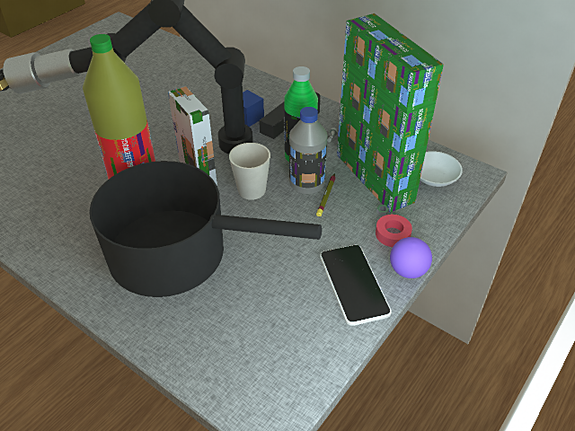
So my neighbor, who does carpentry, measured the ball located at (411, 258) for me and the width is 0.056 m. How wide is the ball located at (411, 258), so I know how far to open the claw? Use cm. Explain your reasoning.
Real size = 5.6 cm (from the question)
Answer: 5.6 cm
